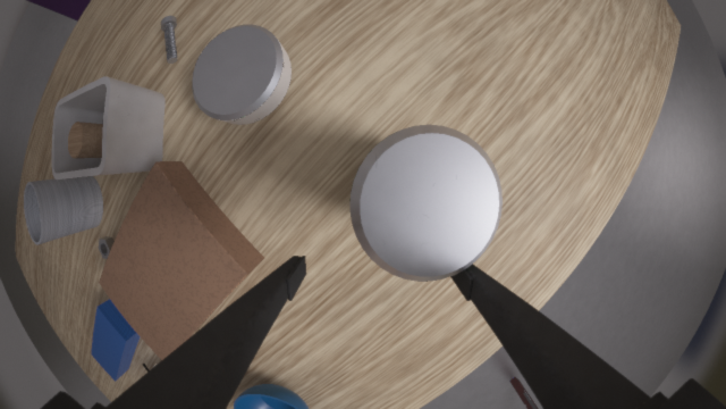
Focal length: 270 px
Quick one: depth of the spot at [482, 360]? 25.1 cm
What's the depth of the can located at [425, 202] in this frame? 10.2 cm
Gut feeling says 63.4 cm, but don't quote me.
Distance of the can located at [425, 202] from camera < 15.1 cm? yes
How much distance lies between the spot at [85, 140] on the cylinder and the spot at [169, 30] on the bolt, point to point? 14 cm
